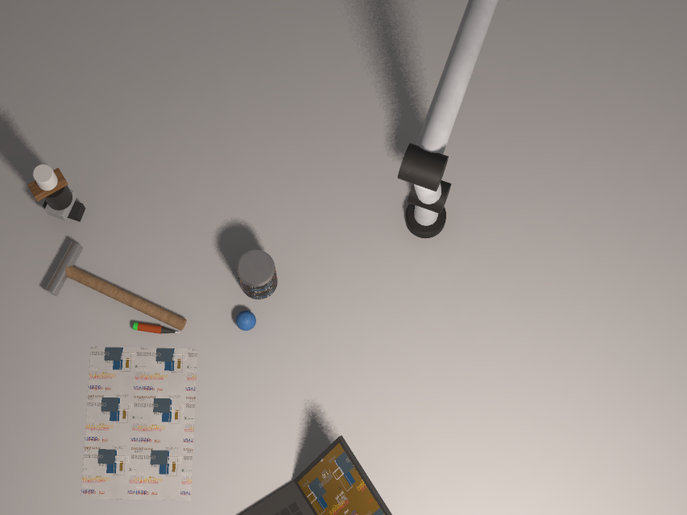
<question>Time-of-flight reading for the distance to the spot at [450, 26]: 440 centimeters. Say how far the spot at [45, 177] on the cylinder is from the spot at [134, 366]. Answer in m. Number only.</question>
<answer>0.58</answer>
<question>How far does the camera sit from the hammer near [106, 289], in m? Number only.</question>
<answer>4.16</answer>
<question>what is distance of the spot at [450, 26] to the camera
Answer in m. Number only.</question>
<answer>4.4</answer>
